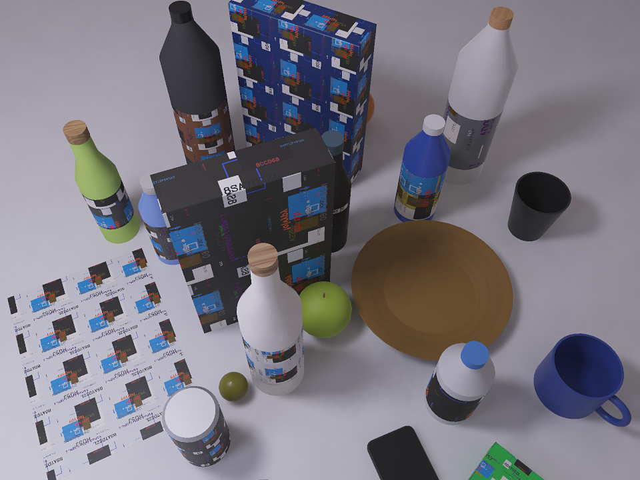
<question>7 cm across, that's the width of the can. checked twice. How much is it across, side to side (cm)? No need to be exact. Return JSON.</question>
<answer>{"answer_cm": 7}</answer>
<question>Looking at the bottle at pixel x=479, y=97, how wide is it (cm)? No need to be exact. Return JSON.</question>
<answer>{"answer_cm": 10}</answer>
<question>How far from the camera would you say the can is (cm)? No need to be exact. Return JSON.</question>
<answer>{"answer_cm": 77}</answer>
